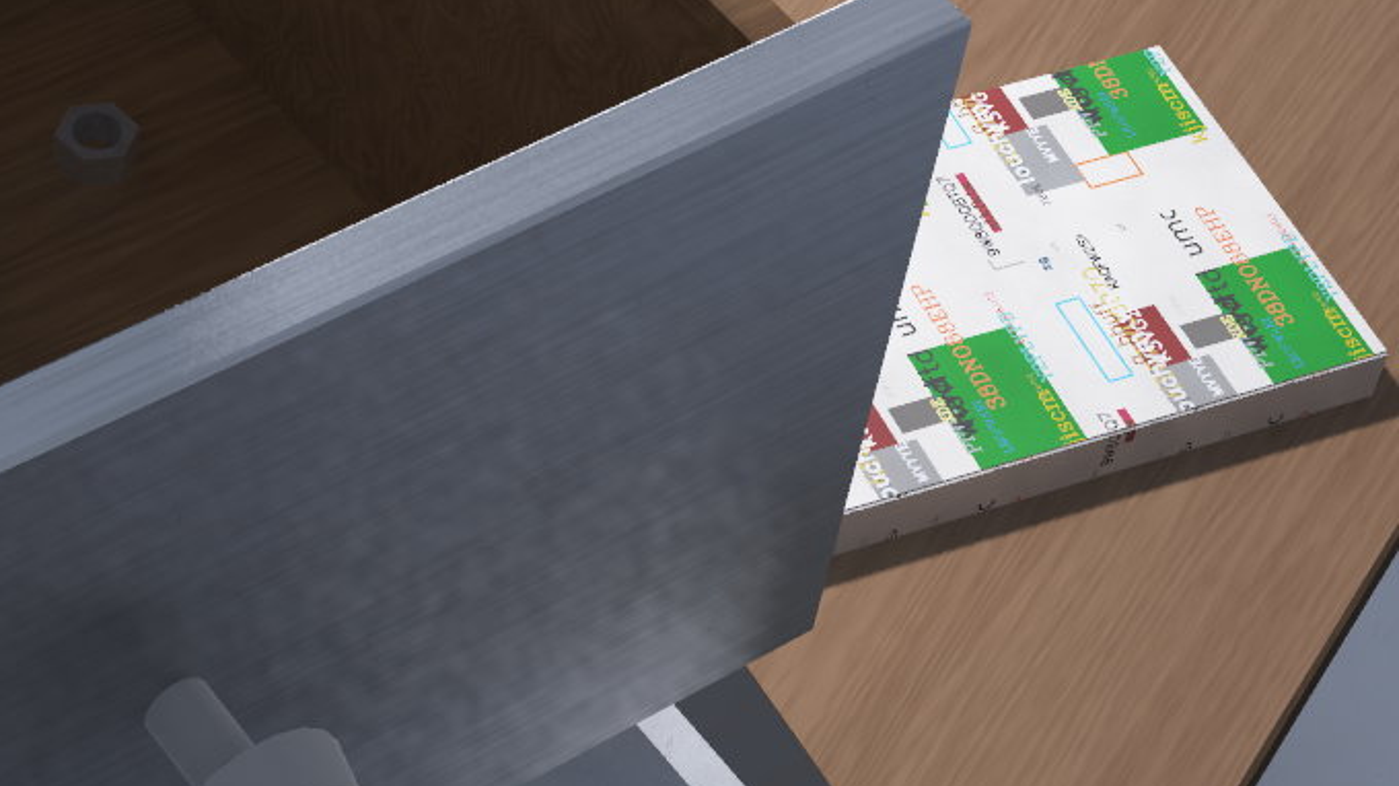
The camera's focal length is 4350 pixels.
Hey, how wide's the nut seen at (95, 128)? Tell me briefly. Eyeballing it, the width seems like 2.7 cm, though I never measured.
I'd estimate 1.4 cm.
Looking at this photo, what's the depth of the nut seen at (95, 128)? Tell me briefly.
Somewhere near 75.1 cm.
